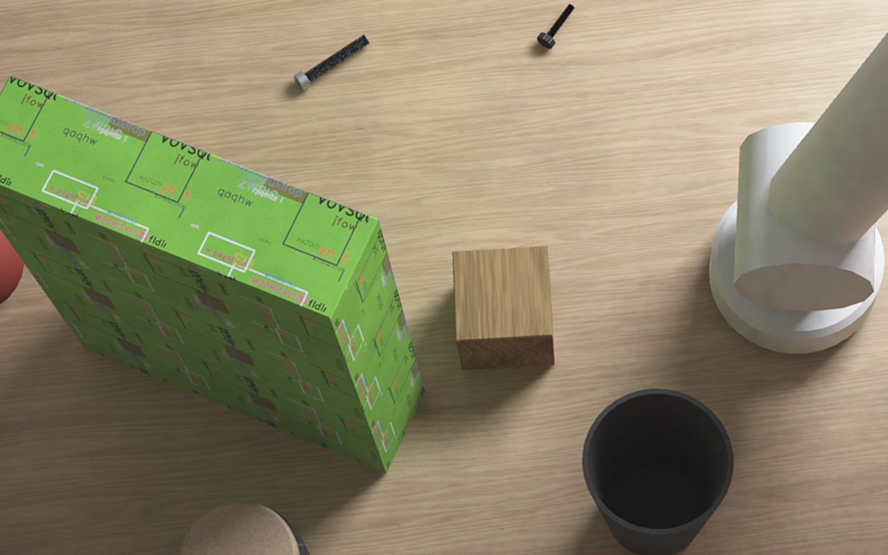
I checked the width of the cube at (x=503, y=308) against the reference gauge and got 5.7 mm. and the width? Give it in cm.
5.7 mm can't be right. It looks like about 5.7 cm.
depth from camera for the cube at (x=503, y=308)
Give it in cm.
About 133.2 cm from the camera.
